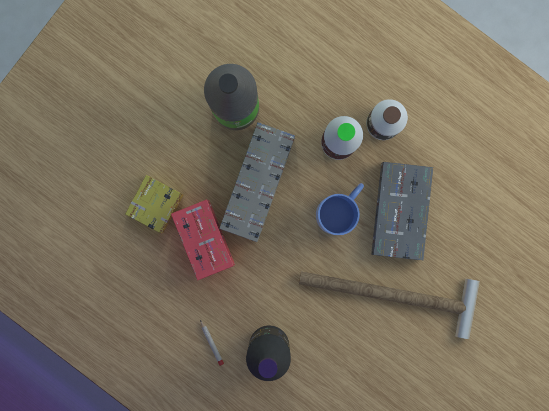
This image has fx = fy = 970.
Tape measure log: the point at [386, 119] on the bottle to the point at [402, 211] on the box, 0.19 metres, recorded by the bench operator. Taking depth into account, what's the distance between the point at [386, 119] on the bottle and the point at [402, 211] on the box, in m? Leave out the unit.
0.19
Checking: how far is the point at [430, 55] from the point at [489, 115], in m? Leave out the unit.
0.16
